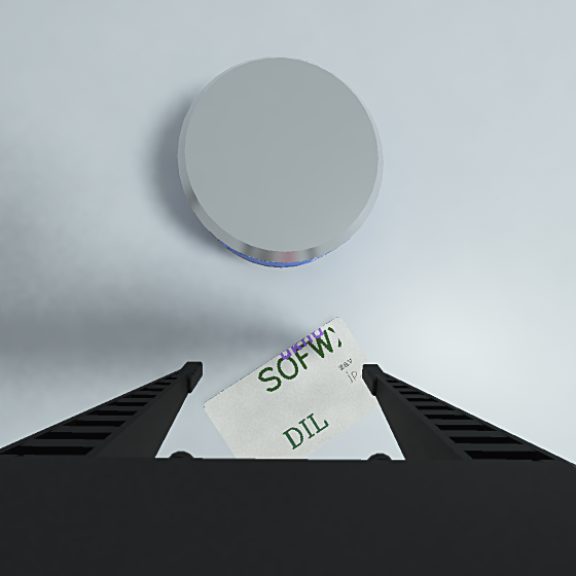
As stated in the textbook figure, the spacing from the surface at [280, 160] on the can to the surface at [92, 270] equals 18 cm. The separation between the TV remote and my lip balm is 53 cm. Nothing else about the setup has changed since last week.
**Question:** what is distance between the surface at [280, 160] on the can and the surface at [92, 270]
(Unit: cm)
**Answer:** 18 cm.

